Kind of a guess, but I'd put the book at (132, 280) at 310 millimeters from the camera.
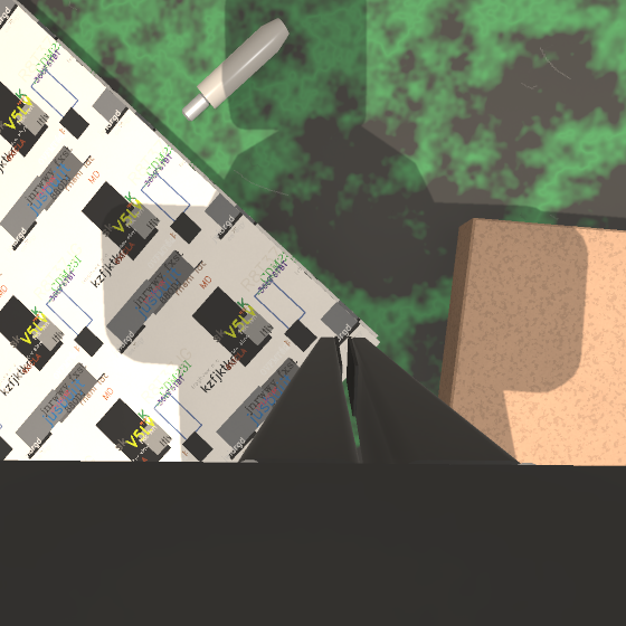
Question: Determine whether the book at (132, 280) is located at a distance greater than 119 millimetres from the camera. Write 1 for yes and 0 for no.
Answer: 1

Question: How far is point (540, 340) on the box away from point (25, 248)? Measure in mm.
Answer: 190 millimetres

